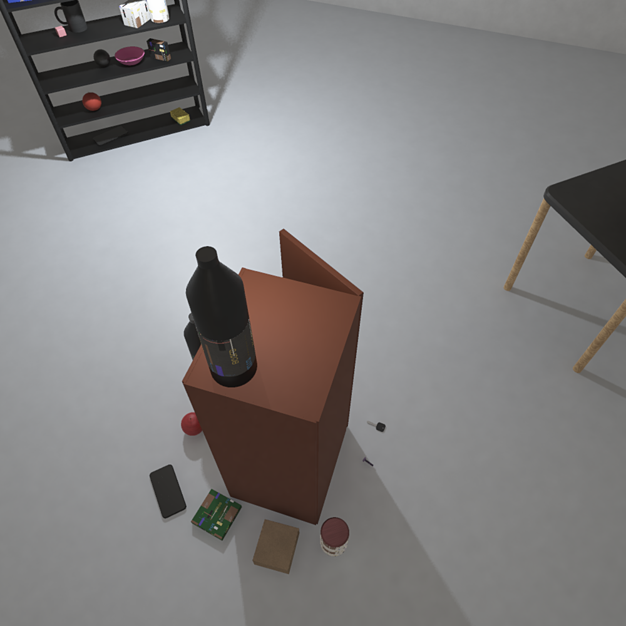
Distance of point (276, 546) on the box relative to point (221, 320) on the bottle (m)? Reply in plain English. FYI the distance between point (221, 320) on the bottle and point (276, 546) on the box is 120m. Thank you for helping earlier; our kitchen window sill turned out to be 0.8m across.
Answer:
120m can't be right. It looks like about 0.837m.
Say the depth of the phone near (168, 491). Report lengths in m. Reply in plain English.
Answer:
Maybe 1.513m.
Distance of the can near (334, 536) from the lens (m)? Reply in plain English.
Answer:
The depth is 1.343m.
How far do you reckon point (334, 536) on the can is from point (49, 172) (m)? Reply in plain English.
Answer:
approx 1.992m
